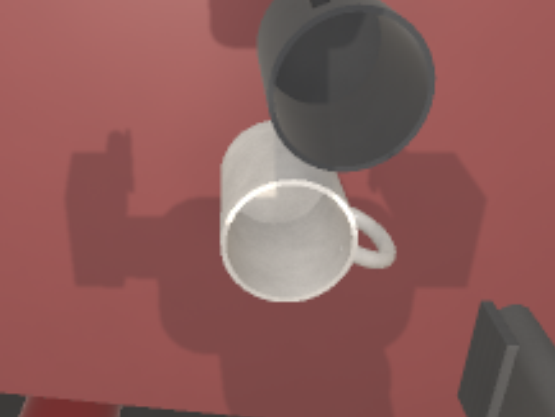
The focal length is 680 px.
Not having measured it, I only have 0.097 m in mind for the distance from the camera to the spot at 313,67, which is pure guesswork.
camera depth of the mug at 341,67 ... 0.432 m.
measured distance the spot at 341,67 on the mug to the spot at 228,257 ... 0.14 m.
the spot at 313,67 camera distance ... 0.43 m.
